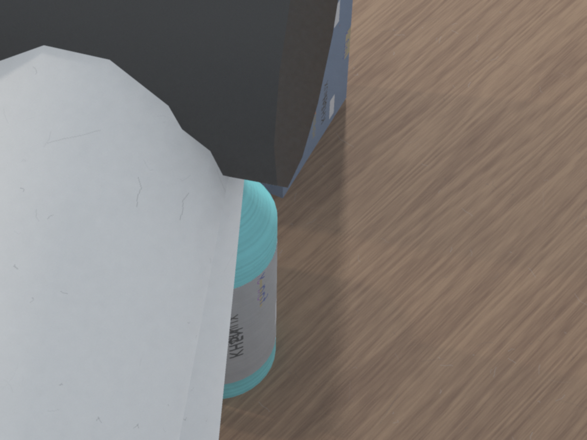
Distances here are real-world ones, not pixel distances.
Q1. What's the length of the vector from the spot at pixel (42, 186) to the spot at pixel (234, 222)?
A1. My estimate is 9.1 centimeters.

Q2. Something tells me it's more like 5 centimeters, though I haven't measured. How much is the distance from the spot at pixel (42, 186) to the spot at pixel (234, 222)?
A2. They're about 9.1 centimeters apart.

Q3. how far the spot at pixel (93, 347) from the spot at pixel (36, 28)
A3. About 8.5 centimeters apart.

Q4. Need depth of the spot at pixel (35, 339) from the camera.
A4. Close to 38.2 centimeters.

